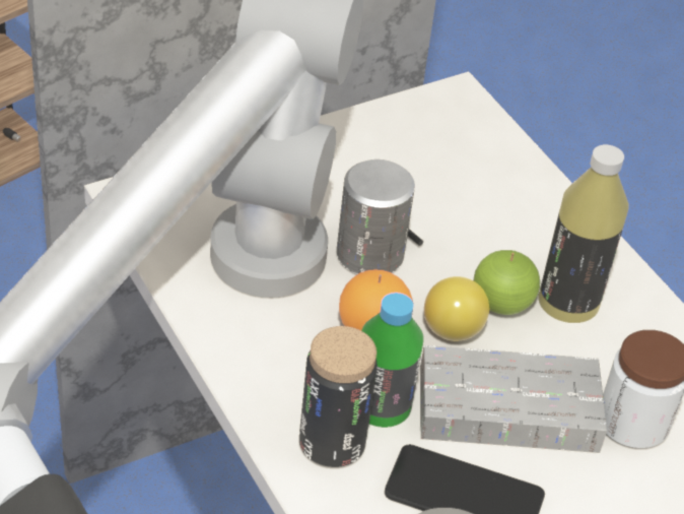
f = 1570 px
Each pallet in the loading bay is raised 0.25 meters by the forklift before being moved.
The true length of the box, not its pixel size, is 0.18 meters.
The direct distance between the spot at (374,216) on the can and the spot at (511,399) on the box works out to 0.24 meters.
